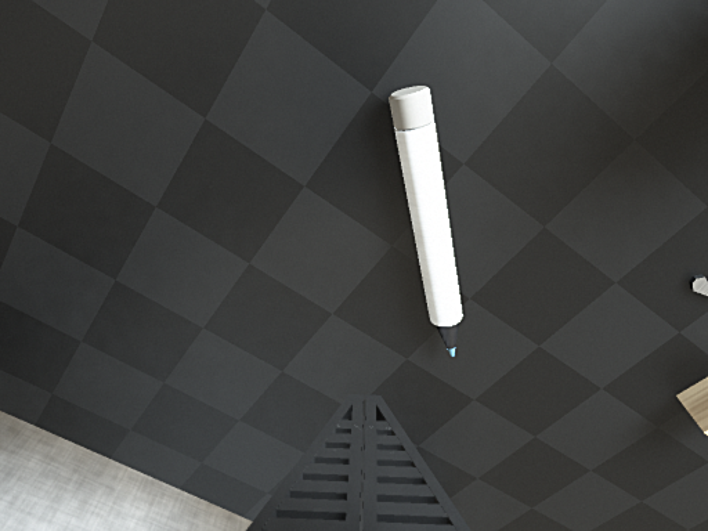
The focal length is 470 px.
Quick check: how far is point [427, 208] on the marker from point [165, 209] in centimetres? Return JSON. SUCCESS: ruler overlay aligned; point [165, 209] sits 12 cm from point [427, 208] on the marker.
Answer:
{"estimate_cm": 12}
